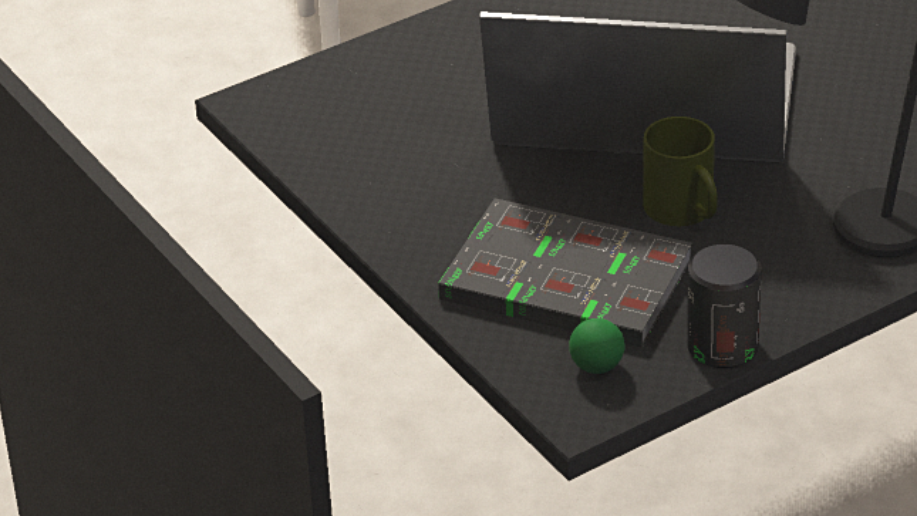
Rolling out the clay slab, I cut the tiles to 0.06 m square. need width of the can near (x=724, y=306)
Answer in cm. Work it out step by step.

Distance ≈ 298.8 cm
Opposite edges: (688, 306), (759, 306)
Apparent span = 759 - 688 = 71 px
Focal length ≈ 2950 px
Real span = distance * apparent span / focal length = 298.8 * 71 / 2950 = 7.2 cm
